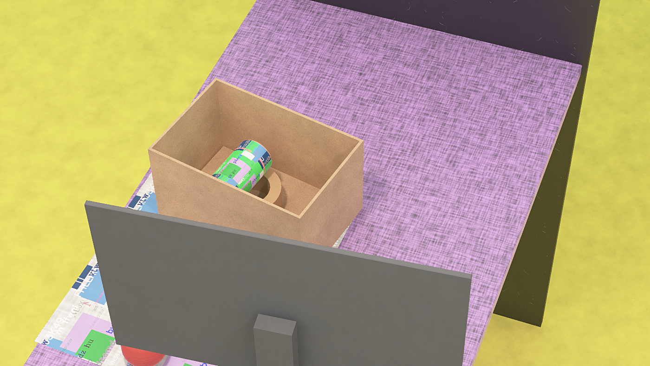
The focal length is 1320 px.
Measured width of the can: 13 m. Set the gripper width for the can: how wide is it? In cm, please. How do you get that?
13 m can't be right, so I'll go by the picture.
Depth ≈ 226.6 cm
Opposite edges: (231, 154), (258, 180)
Apparent size = √((258 − 231)² + (180 − 154)²) = 37 px
Physical size = depth × apparent size / focal length = 226.6 × 37 / 1320 = 6.4 cm
